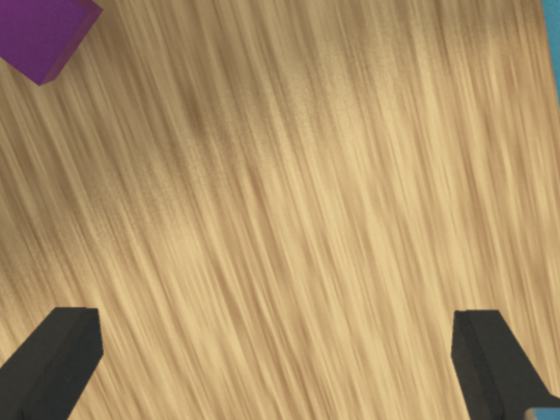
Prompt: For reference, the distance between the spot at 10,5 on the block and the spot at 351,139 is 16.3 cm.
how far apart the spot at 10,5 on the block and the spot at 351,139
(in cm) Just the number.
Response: 16.3

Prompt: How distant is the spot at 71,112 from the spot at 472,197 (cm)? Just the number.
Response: 20.1

